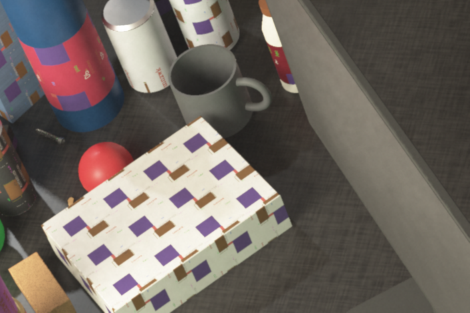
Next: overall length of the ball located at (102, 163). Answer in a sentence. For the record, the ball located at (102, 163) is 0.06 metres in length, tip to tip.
The overall length of the ball located at (102, 163) works out to 0.06 metres.
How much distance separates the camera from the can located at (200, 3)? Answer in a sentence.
The camera is separated from the can located at (200, 3) by 2.59 metres.
